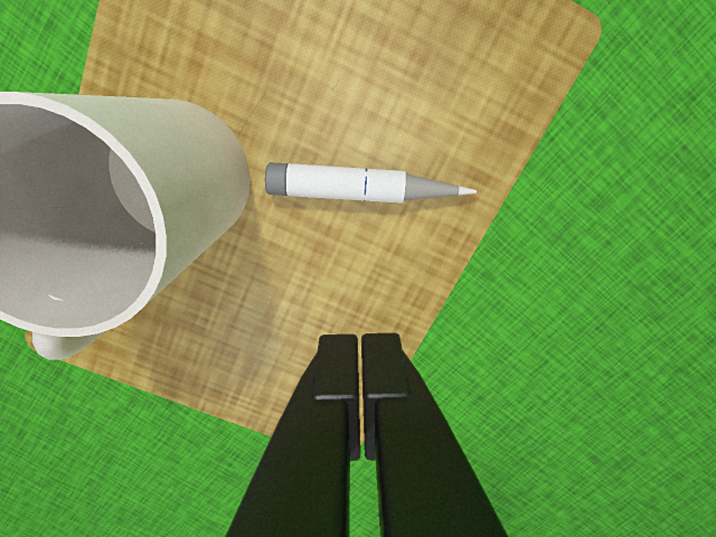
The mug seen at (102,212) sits 21.3 centimetres from the camera.
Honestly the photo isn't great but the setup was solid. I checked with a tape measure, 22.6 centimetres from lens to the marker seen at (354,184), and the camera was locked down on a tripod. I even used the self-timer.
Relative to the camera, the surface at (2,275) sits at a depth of 15.7 centimetres.
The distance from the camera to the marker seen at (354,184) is 22.6 centimetres.
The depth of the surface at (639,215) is 25 centimetres.
